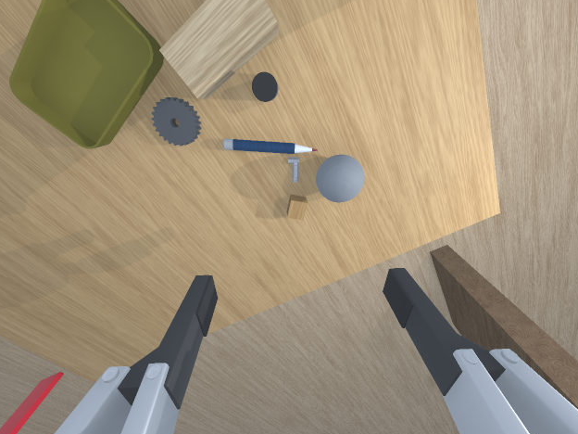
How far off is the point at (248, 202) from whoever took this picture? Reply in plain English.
I'd say 34.2 centimeters.

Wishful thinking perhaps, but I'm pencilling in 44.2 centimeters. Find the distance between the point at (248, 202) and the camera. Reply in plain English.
It's 34.2 centimeters away.

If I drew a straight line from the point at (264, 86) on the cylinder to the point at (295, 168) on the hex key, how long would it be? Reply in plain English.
11 centimeters

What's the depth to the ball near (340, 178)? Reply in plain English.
26.4 centimeters from the camera.

